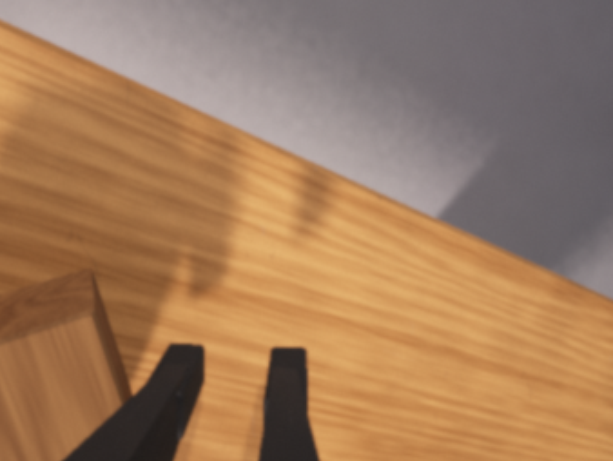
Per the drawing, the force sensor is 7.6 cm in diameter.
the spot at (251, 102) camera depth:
99.6 cm
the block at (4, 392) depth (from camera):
9.5 cm
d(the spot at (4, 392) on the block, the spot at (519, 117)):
136 cm
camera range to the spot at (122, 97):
12.9 cm
